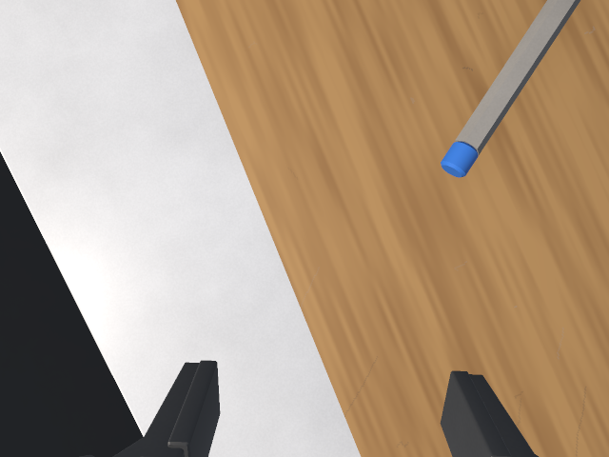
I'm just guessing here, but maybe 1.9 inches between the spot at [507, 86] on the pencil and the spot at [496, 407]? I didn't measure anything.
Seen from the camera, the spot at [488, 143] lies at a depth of 5.8 inches.
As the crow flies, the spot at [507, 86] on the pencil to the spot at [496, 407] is 4.1 inches.
